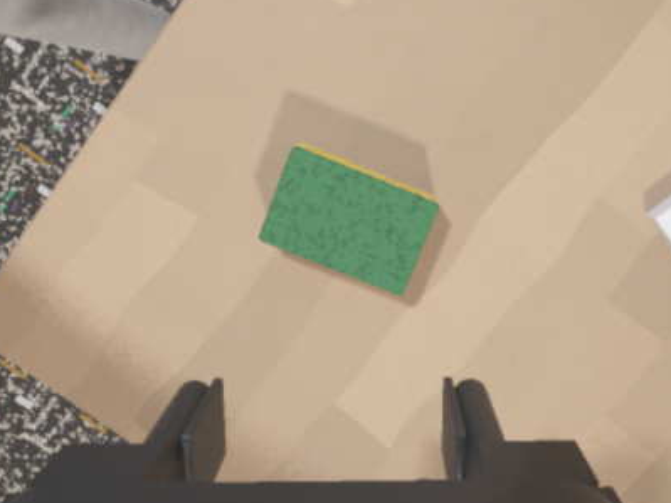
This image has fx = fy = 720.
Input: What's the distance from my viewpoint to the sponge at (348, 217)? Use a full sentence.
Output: The camera depth at the sponge at (348, 217) is 403 mm.
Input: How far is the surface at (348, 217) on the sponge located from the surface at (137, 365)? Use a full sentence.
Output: The 3D distance between the surface at (348, 217) on the sponge and the surface at (137, 365) comes to 177 mm.
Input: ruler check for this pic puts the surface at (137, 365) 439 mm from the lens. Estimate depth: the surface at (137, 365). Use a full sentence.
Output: The camera depth at the surface at (137, 365) is 439 mm.
